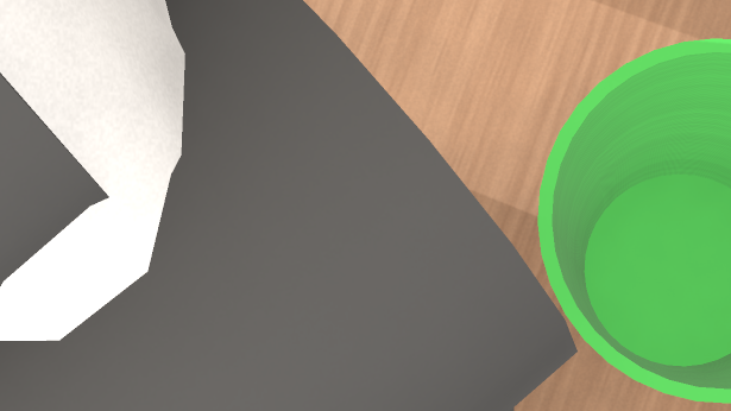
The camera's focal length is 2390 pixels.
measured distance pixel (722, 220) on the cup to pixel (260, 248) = 9.1 inches
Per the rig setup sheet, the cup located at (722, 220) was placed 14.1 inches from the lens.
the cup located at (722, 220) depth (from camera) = 14.1 inches
